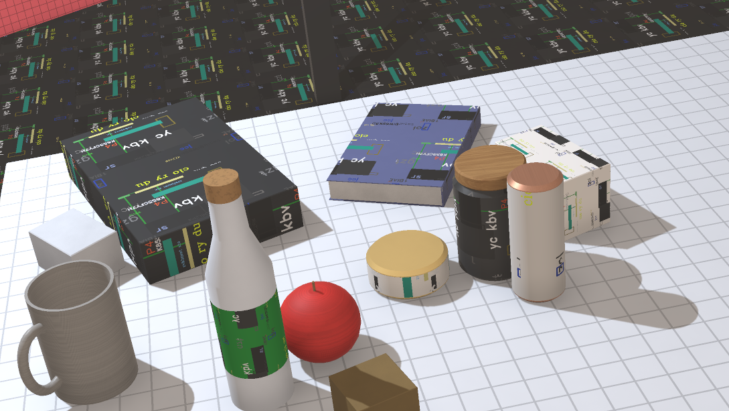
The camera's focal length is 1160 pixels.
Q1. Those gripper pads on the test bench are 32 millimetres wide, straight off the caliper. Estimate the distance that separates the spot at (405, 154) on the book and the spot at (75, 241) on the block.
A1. about 401 millimetres

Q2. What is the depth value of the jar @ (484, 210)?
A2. about 1142 millimetres

